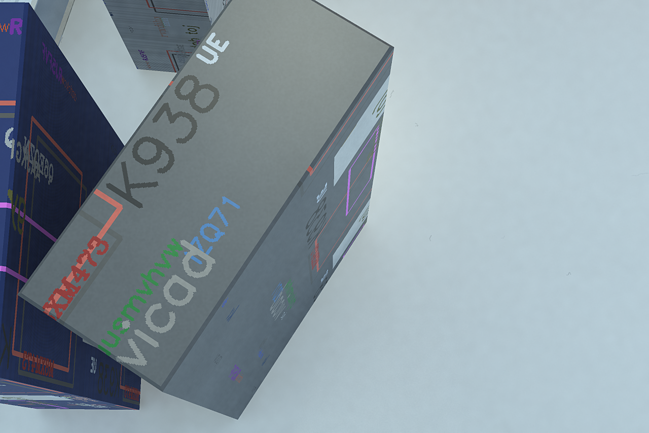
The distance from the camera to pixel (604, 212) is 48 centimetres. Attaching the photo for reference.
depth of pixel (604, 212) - 48 centimetres.
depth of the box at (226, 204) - 26 centimetres.
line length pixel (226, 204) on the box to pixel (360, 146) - 7 centimetres.
